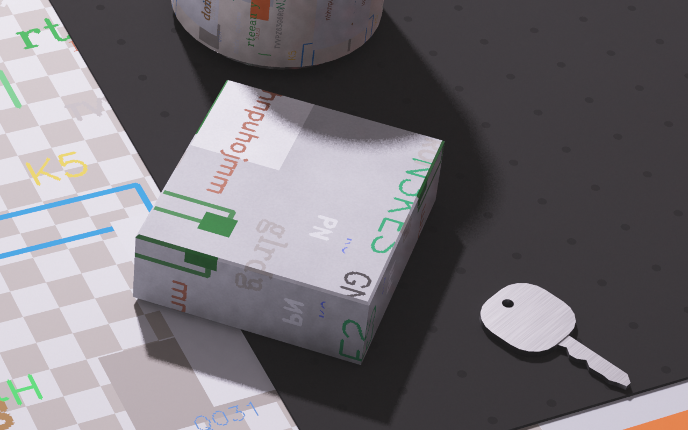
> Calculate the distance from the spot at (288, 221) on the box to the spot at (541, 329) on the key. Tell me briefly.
About 8.9 cm, straight-line.
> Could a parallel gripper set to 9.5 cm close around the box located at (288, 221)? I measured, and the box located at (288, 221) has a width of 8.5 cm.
yes
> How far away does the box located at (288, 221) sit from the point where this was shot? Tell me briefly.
Depth: 79.1 cm.
